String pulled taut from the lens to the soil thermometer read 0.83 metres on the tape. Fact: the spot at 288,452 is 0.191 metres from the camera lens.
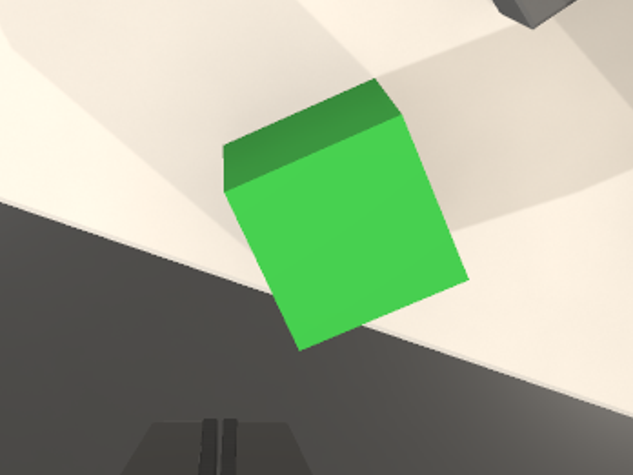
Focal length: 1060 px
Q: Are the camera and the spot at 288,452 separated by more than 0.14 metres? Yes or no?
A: yes
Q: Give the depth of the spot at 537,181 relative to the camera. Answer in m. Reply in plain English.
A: Measured from the camera, the spot at 537,181 is 0.376 metres away.
